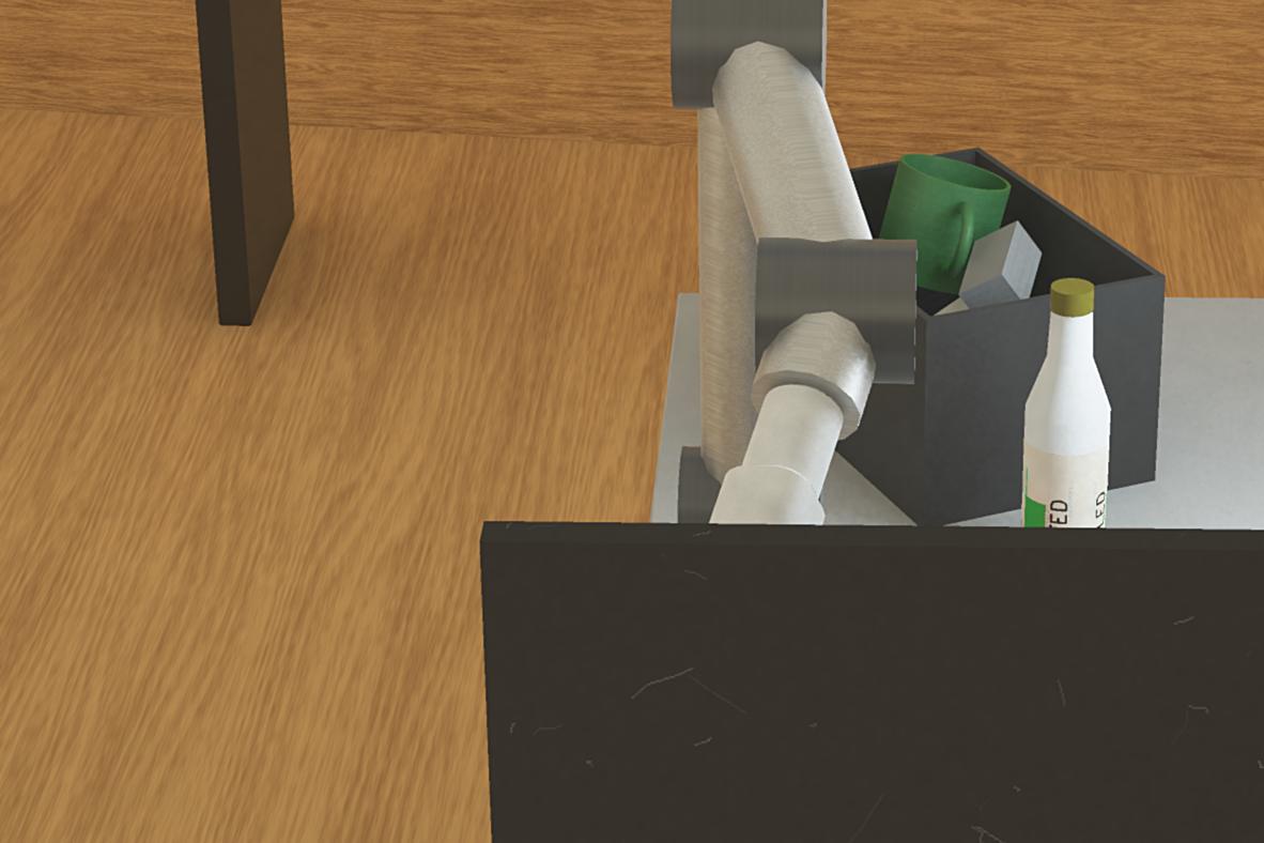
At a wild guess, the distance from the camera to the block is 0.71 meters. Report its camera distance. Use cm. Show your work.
Physical size ≈ 5.2 cm
Opposite edges: (970, 258), (1034, 276)
Size in pixels = √((1034 − 970)² + (276 − 258)²) = 66 px
Focal length ≈ 3510 px
Depth = focal length × physical size / size in pixels = 3510 × 5.2 / 66 = 276.5 cm
